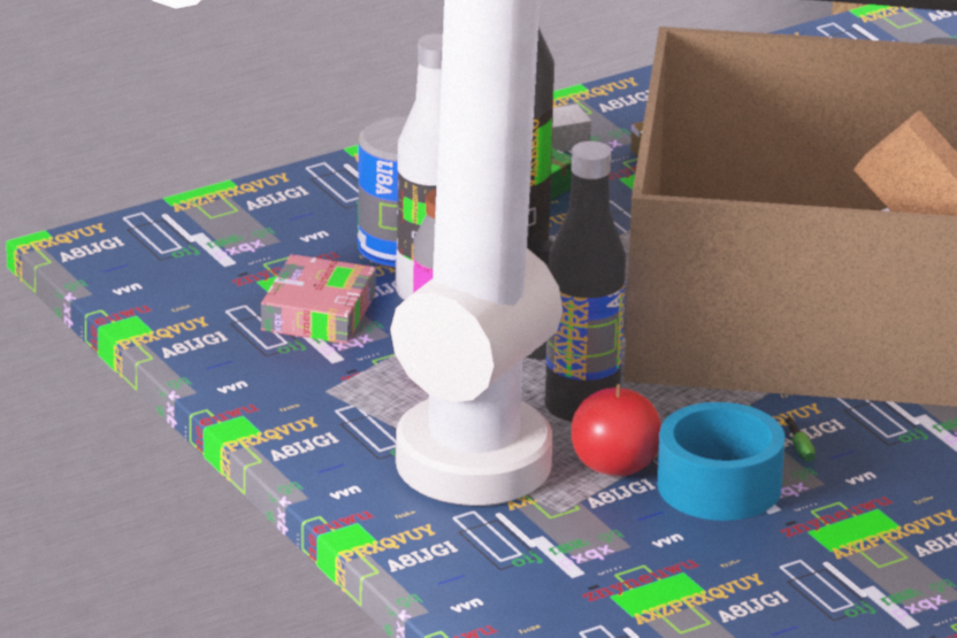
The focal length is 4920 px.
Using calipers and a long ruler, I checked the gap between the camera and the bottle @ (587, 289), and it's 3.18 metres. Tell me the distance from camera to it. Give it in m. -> 3.18 metres
